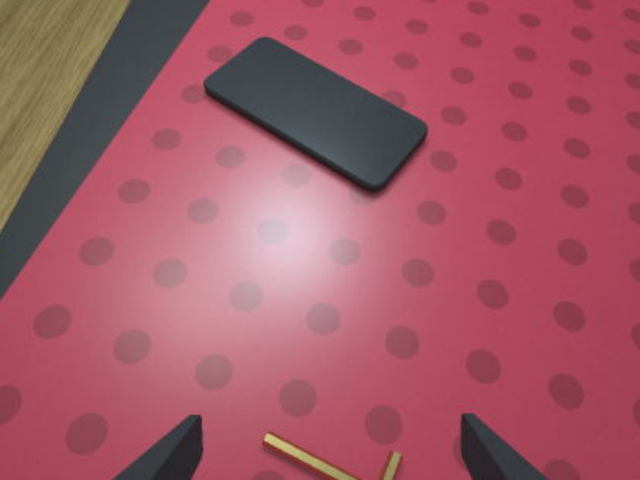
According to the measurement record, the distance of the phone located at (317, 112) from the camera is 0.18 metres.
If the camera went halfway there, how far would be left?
0.09 metres
